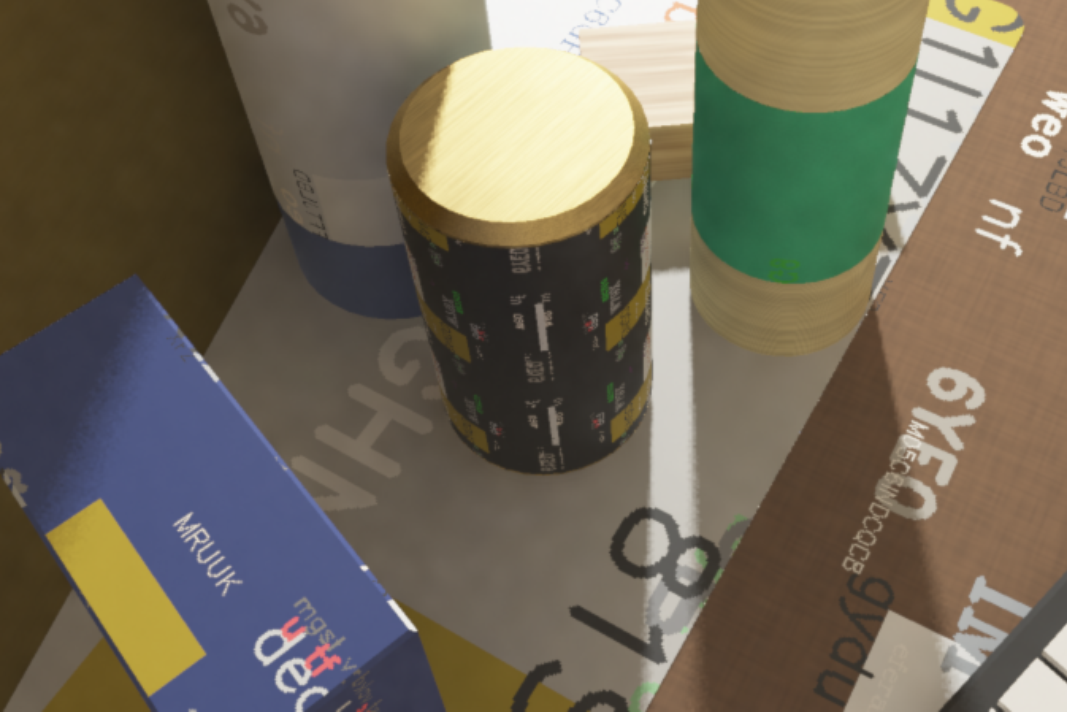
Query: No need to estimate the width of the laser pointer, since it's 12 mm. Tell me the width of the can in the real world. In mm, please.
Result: approximately 63 mm
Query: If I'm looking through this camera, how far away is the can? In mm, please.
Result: approximately 327 mm
